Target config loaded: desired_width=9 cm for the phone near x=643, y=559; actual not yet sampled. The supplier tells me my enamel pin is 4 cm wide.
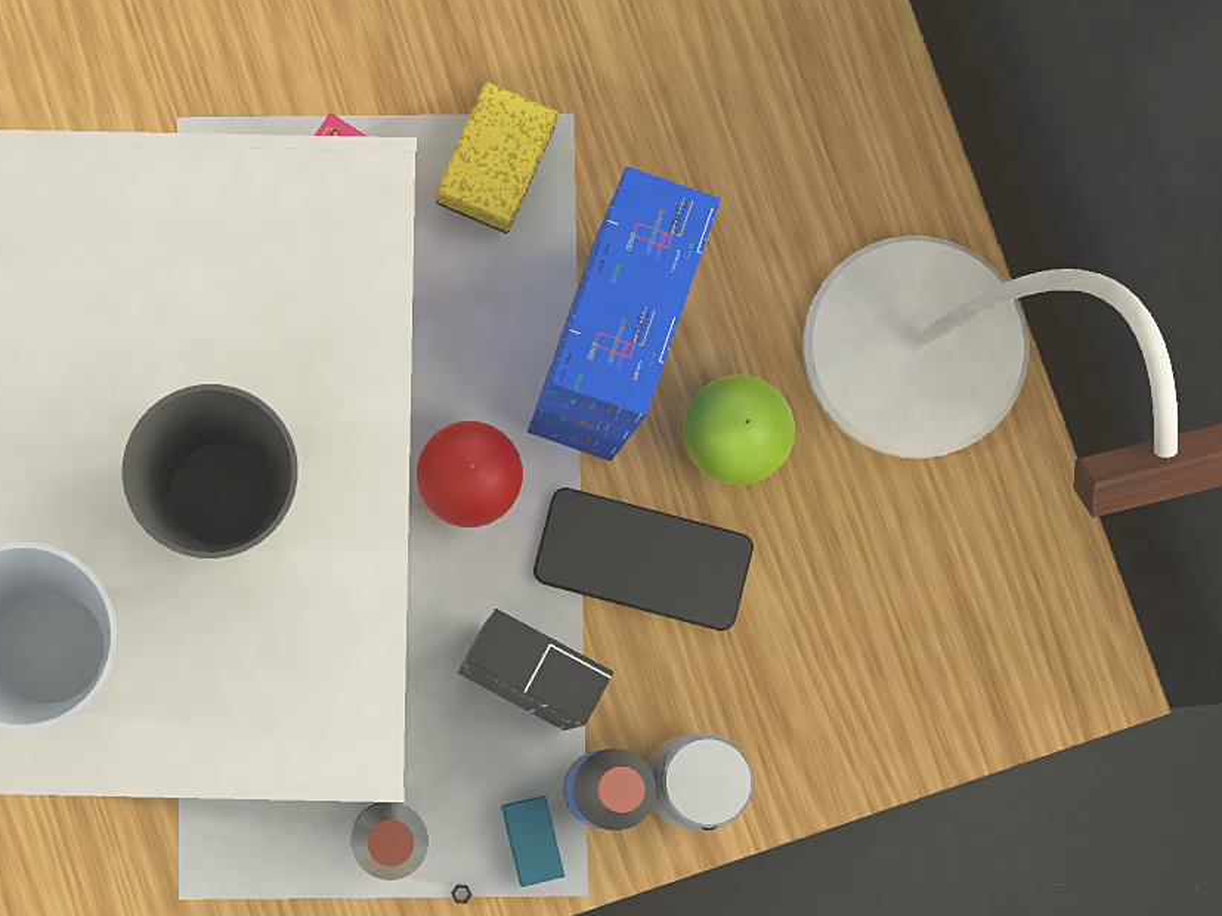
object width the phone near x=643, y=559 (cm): 7
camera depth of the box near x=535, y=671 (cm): 154
